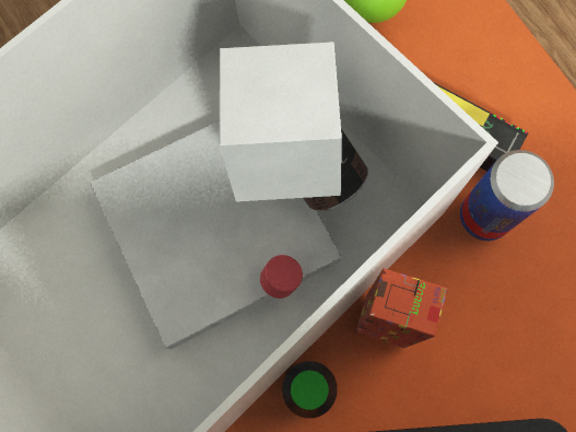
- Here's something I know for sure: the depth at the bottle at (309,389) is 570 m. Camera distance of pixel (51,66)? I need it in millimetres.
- 572 mm.
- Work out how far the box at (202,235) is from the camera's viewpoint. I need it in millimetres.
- Roughly 679 mm from the viewpoint.
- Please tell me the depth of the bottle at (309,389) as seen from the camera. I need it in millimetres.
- About 568 mm, going by the photo. Is 570 m a typo?
